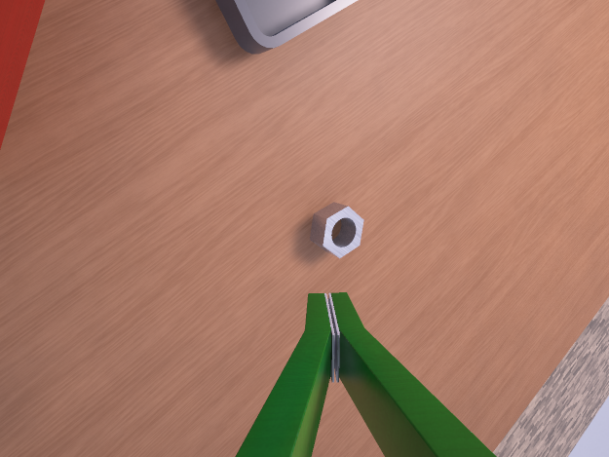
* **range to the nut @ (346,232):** 263 millimeters
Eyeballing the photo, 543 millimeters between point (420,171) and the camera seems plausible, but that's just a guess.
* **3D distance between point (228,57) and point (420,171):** 175 millimeters
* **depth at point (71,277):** 184 millimeters
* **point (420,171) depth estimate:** 298 millimeters
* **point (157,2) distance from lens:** 176 millimeters
